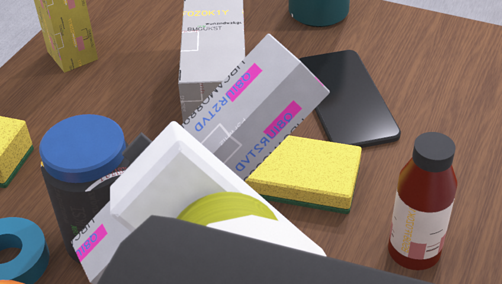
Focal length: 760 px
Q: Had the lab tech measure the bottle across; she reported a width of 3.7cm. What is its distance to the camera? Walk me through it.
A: Actual size = 3.7 cm (from the question)
Endpoints: (396, 195), (452, 206)
Size in the image = √((452 − 396)² + (206 − 195)²) = 57 px
Distance from the camera = focal length × actual size / size in the image = 760 × 3.7 / 57 = 49.3 cm
